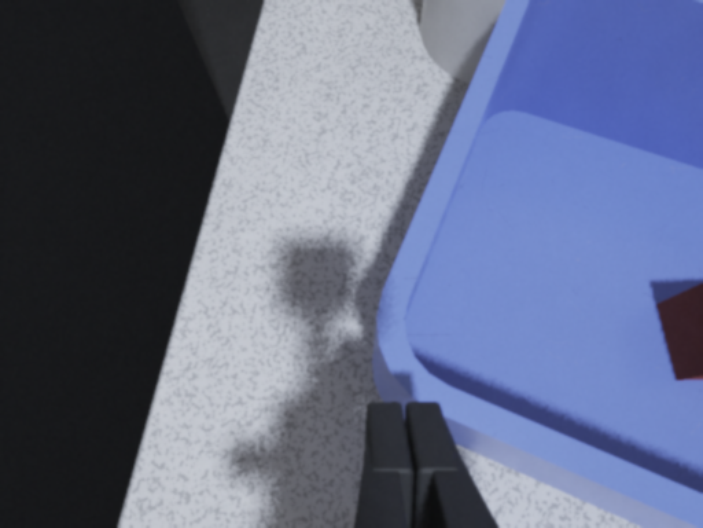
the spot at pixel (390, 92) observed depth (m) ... 0.26
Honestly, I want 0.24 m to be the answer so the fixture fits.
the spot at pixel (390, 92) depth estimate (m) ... 0.26
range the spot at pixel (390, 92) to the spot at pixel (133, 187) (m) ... 0.55
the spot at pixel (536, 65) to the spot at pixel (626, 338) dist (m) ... 0.13
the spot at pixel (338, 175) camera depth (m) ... 0.24
